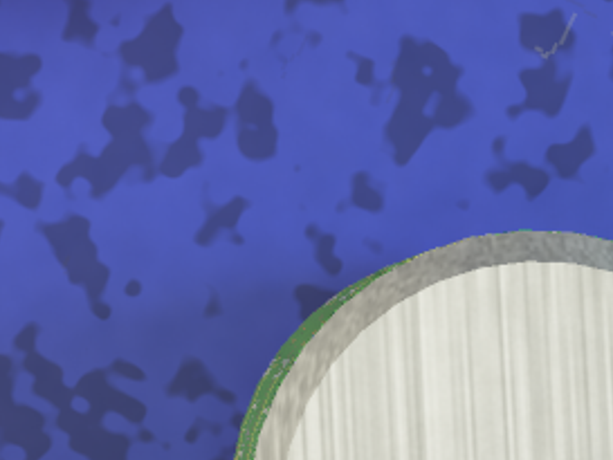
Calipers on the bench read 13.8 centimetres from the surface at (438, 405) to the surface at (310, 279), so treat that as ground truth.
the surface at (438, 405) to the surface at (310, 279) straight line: 13.8 centimetres
